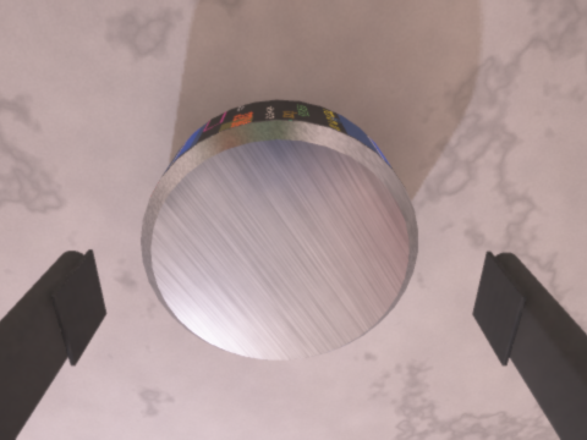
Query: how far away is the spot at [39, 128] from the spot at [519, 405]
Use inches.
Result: 9.4in
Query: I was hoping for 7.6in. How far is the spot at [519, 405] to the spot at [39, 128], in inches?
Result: 9.4in
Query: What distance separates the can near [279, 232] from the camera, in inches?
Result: 5in
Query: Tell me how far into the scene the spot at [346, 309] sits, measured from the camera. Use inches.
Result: 5.6in
